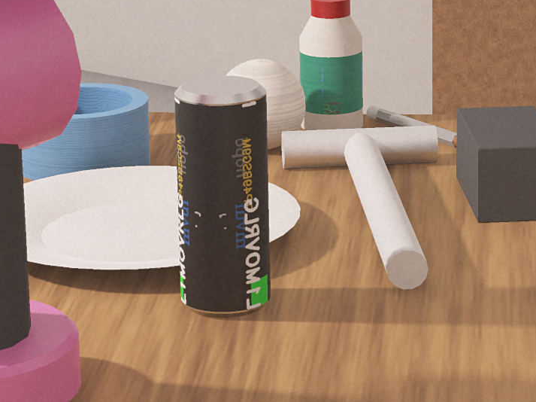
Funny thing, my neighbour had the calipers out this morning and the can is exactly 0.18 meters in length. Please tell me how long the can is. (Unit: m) 0.18
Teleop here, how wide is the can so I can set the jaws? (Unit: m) 0.07
